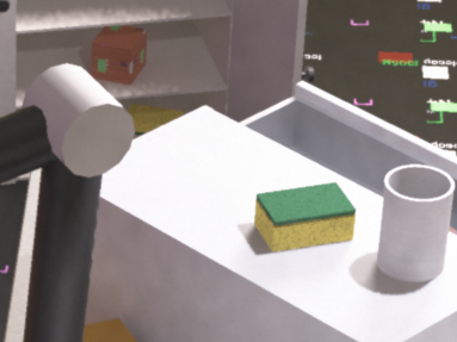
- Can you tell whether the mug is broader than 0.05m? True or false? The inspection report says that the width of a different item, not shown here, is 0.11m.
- true
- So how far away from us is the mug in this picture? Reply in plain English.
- The camera sees the mug at a depth of 2.84m.
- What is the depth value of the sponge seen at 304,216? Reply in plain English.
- The sponge seen at 304,216 sits 2.91m from the camera.
